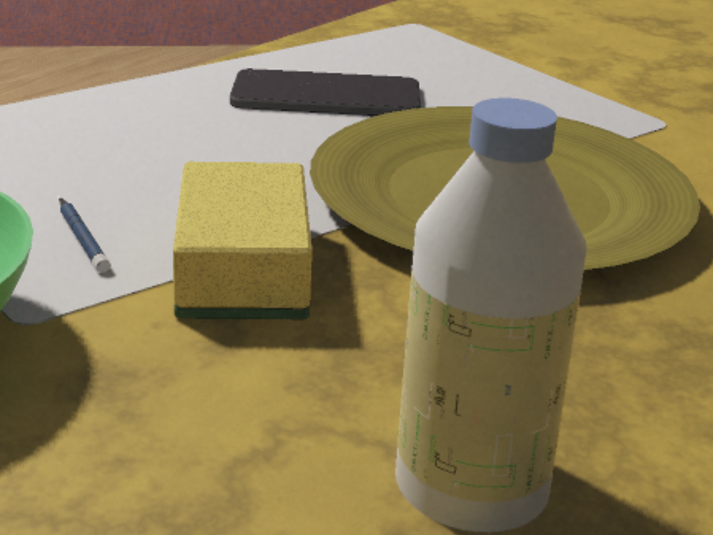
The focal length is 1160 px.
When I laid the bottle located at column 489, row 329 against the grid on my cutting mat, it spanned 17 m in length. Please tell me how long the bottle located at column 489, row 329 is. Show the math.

17 m can't be right, so I'll go by the picture.
Depth ≈ 43.9 cm
Opposite edges: (459, 527), (521, 98)
Size in the image = √((521 - 459)² + (527 - 98)²) = 433 px
Actual size = depth · size in the image / focal length = 43.9 · 433 / 1160 = 16.4 cm
